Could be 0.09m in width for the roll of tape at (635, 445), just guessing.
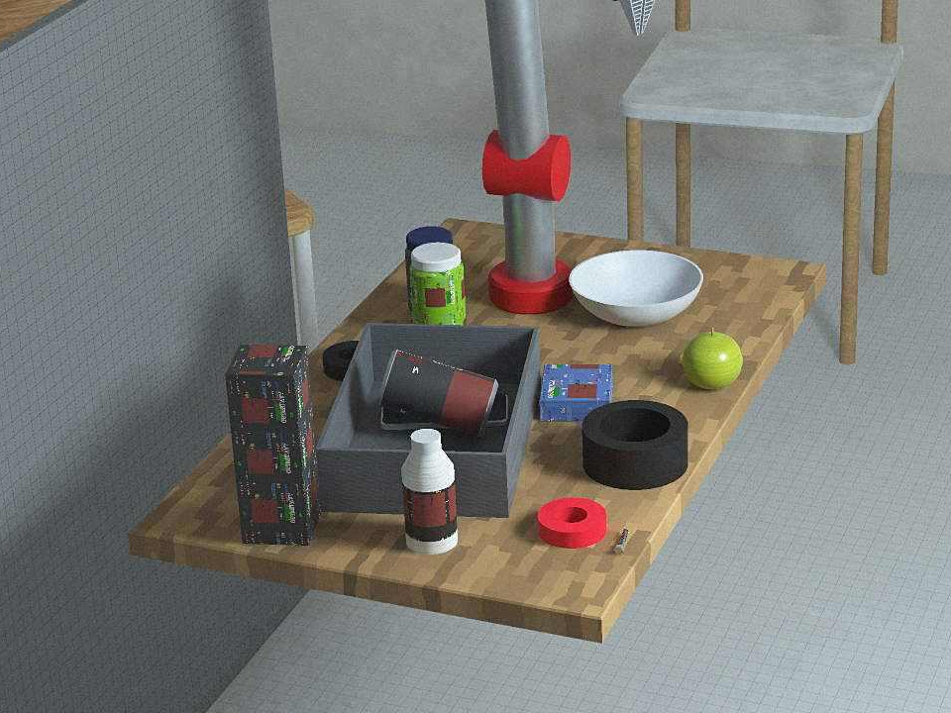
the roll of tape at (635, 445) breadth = 0.11m
